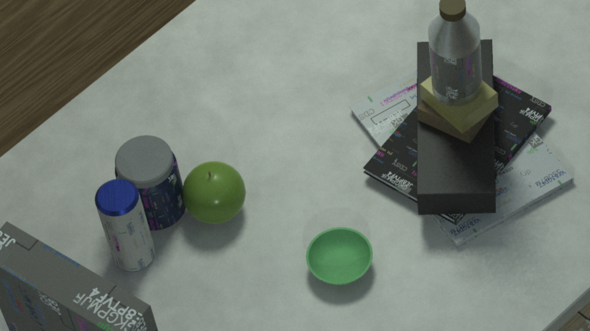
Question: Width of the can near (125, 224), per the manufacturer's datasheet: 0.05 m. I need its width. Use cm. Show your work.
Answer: Physical size ≈ 5.0 cm (as stated)
So the width is 5.0 cm.
